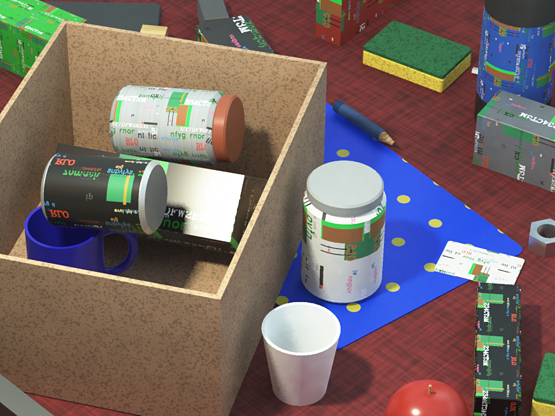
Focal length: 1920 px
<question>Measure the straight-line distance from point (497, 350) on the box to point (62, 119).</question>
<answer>~58cm</answer>
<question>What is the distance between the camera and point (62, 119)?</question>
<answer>~215cm</answer>
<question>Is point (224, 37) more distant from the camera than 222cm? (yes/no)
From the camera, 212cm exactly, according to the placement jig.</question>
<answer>no</answer>
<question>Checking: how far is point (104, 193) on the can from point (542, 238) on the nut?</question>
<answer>~46cm</answer>
